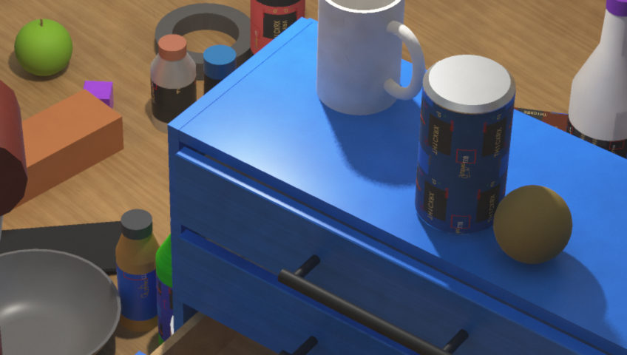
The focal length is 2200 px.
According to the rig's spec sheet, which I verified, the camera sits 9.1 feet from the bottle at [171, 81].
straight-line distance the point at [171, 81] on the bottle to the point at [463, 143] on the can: 3.2 feet
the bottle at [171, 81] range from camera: 9.1 feet
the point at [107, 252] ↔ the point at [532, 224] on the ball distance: 3 feet
